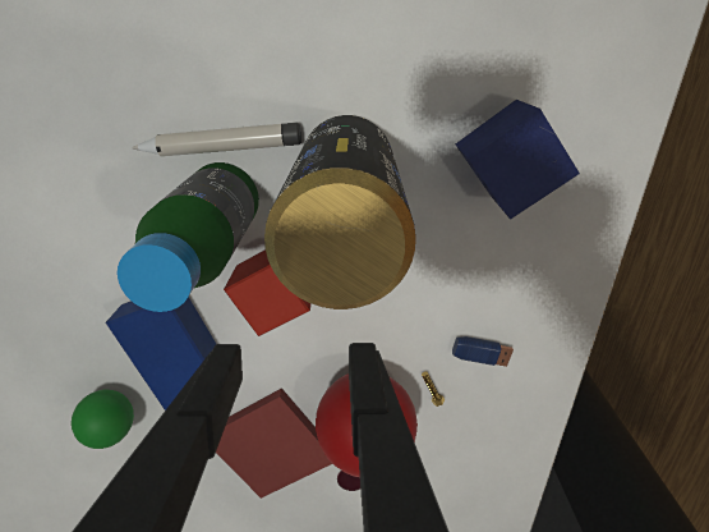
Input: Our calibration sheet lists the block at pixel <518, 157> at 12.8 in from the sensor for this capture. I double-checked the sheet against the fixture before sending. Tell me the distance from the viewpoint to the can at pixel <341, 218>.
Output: approx. 8.5 in
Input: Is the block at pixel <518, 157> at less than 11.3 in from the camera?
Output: nope
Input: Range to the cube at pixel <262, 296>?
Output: approx. 14.7 in
